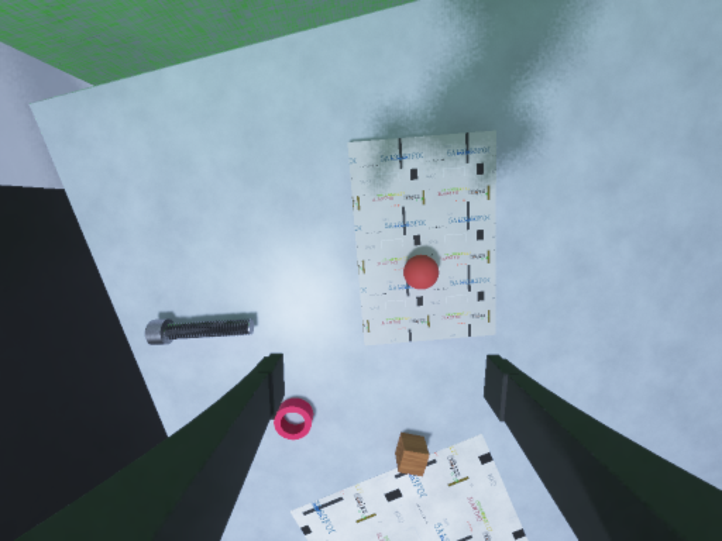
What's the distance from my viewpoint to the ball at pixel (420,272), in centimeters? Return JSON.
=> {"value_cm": 34}
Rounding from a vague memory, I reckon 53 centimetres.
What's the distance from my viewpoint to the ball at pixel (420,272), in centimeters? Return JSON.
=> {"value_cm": 34}
